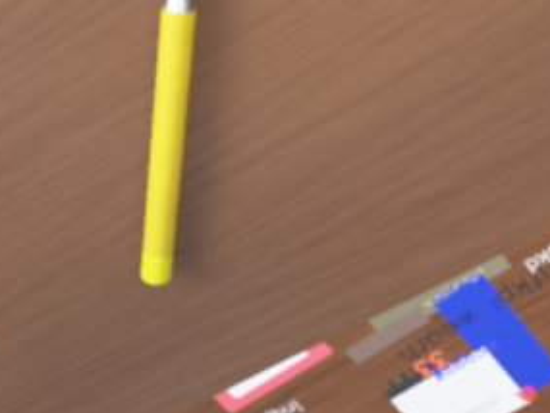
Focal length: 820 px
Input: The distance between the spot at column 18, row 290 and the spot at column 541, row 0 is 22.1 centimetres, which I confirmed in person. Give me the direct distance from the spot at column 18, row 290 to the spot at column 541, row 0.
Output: I get 22.1 centimetres.
